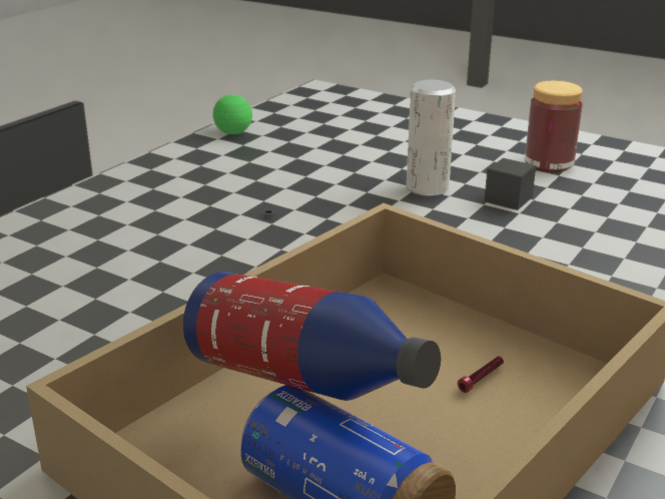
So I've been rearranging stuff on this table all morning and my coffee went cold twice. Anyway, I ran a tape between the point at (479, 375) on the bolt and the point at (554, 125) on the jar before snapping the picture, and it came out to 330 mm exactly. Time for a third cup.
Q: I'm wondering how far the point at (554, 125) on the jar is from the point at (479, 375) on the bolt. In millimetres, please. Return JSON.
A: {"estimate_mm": 330}
